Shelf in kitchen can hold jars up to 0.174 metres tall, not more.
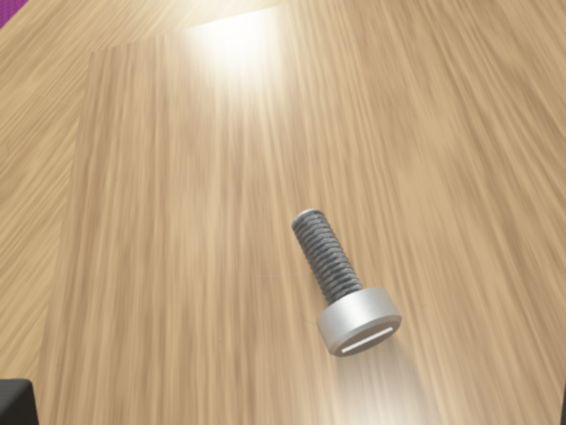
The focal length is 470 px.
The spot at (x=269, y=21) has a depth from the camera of 0.303 metres.
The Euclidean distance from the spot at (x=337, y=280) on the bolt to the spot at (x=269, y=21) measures 0.194 metres.
